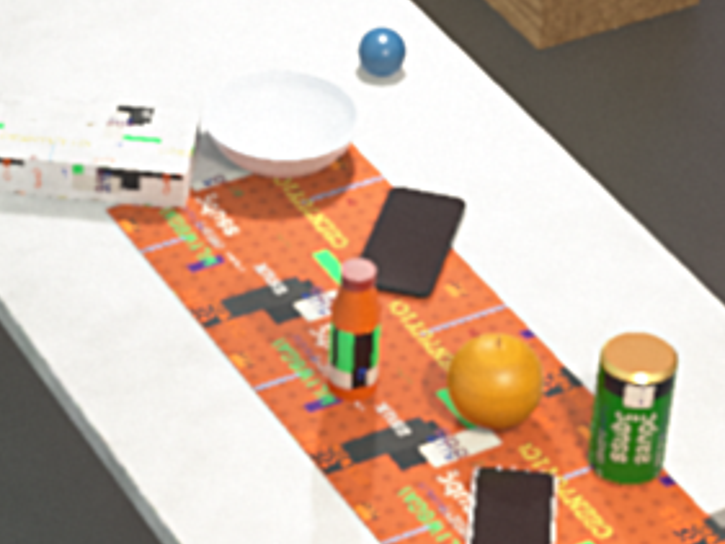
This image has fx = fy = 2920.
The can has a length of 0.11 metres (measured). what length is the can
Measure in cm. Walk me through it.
Actual size = 11.0 cm (your figure)
There's nothing to calculate: the length is 11.0 cm.
